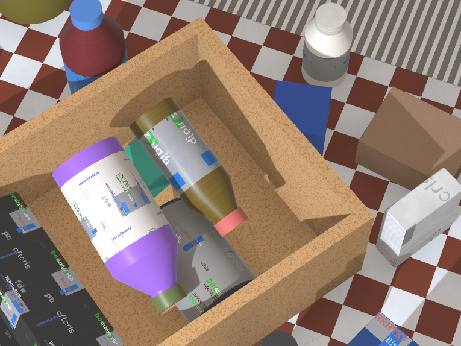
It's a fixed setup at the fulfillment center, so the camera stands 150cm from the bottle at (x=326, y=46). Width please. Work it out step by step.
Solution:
Distance ~ 150.0 cm (as stated)
Edges: (304, 41), (350, 48)
Span in the image = sqrt((350 - 304)**2 + (48 - 41)**2) = 47 px
Focal length ~ 1170 px
True span = distance * span in the image / focal length = 150.0 * 47 / 1170 = 6.0 cm
